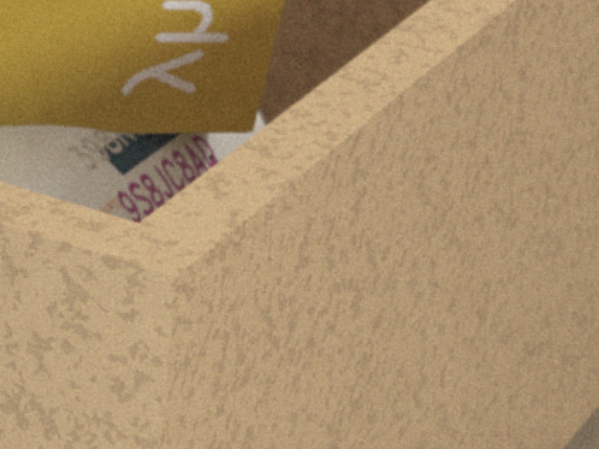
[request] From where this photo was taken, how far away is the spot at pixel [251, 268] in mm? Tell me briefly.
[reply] Depth: 398mm.
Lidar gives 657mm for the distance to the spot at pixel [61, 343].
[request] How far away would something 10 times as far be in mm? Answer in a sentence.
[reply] That comes to 6570mm.
